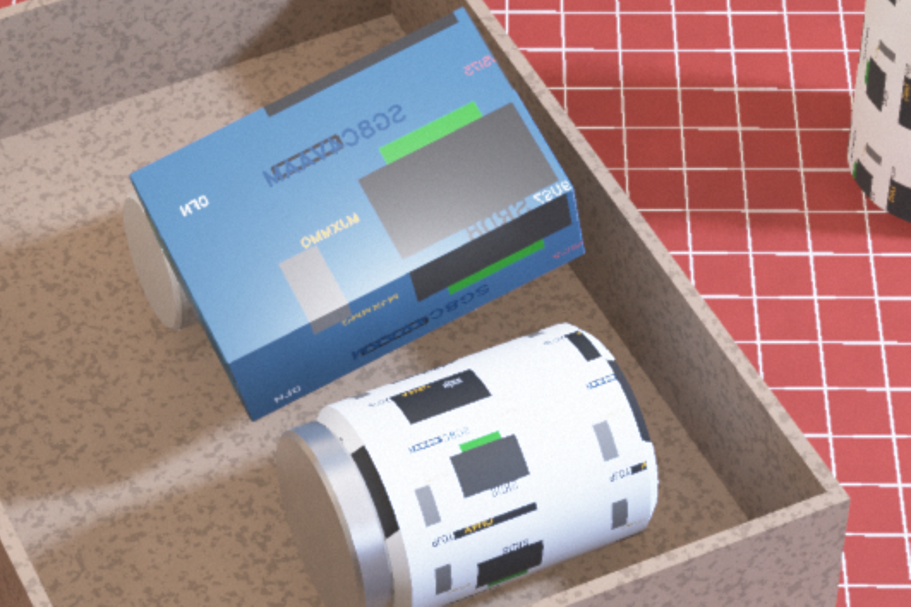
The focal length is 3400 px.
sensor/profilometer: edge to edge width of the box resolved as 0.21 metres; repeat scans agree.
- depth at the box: 1.83 metres
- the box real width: 0.21 metres
